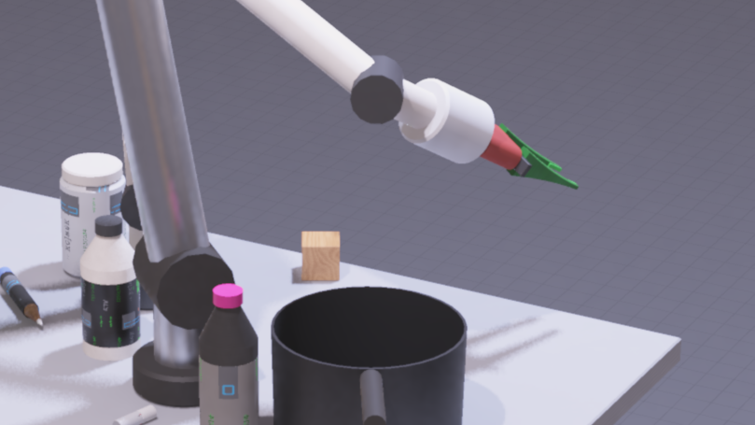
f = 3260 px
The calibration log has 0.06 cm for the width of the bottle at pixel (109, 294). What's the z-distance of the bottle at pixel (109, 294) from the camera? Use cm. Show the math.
0.06 cm can't be right, so I'll go by the picture.
Actual size ≈ 6.2 cm
Endpoints: (81, 288), (139, 287)
Size in pixels = √((139 − 81)² + (288 − 287)²) = 58 px
Distance from the camera = focal length × actual size ÷ size in pixels = 3260 × 6.2 ÷ 58 = 348.5 cm
